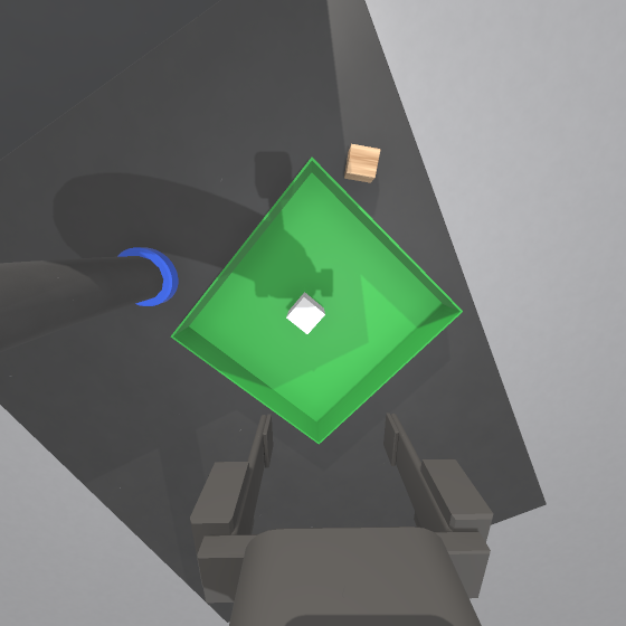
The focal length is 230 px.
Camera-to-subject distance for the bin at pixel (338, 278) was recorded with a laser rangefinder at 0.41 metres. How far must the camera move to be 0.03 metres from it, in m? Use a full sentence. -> Going by the figure you gave, it's 0.38 metres.
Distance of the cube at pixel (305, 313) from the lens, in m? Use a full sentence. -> The camera is separated from the cube at pixel (305, 313) by 0.38 metres.
